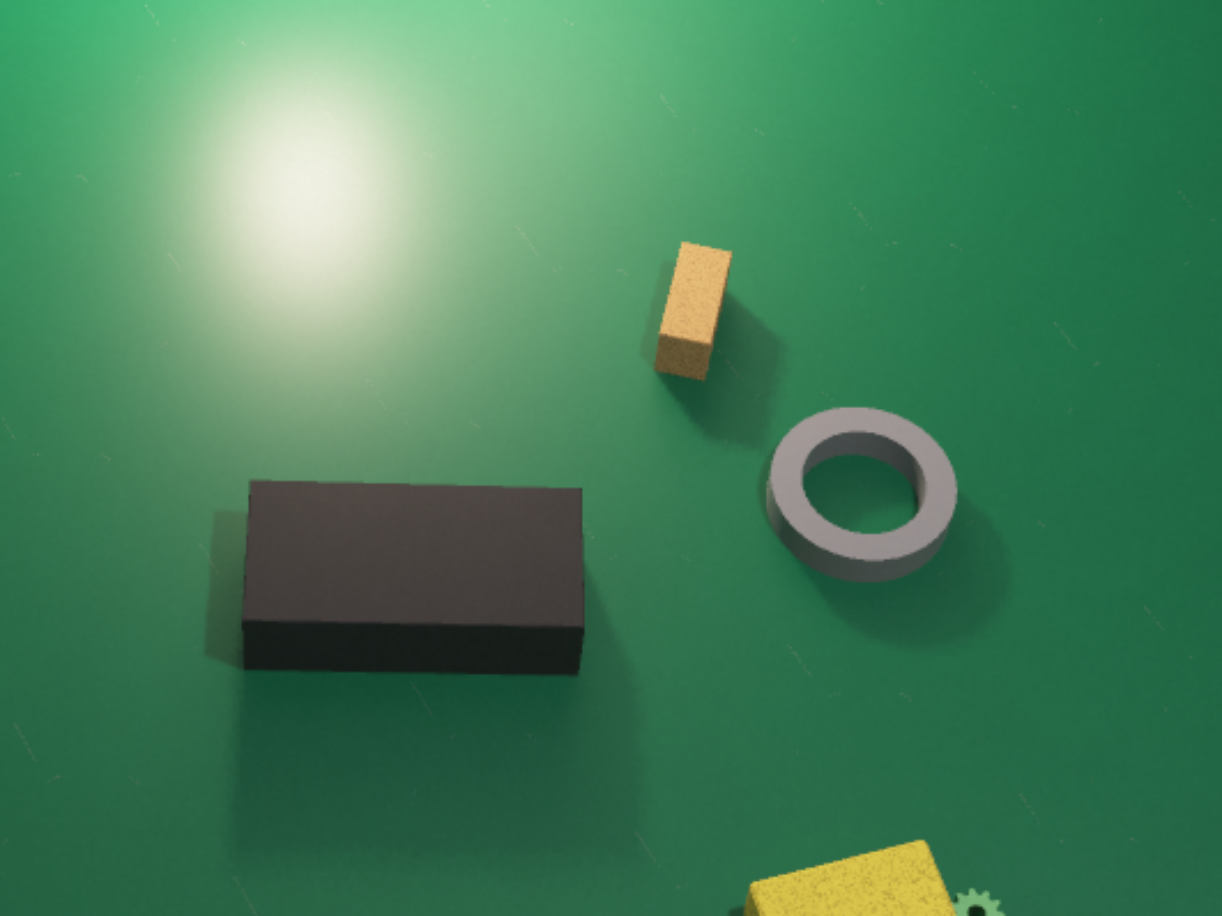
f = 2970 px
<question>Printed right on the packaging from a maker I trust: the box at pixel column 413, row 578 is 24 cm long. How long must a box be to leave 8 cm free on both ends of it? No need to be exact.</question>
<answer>40 cm</answer>
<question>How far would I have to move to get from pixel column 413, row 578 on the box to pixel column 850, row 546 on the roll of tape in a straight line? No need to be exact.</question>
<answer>33 cm</answer>
